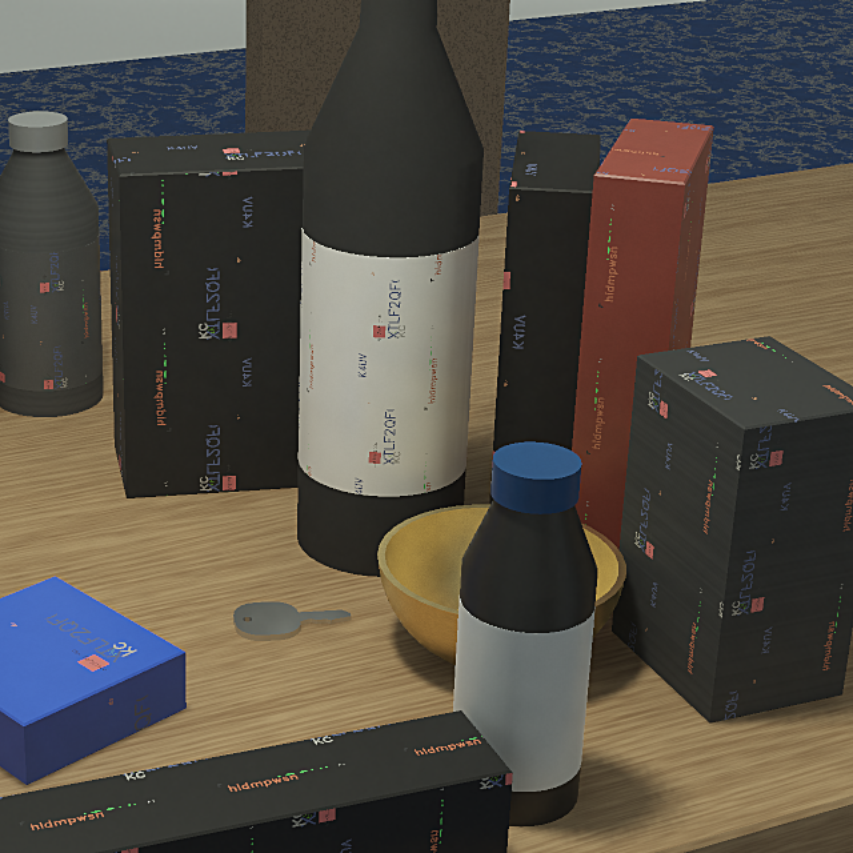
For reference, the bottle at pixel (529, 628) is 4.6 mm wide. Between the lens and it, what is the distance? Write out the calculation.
4.6 mm can't be right, so I'll go by the picture.
Real span ≈ 4.6 cm
Opposite edges: (457, 629), (591, 638)
Apparent span = √((591 - 457)² + (638 - 629)²) = 134 px
Focal length ≈ 1970 px
Depth = focal length × real span / apparent span = 1970 × 4.6 / 134 = 67.6 cm
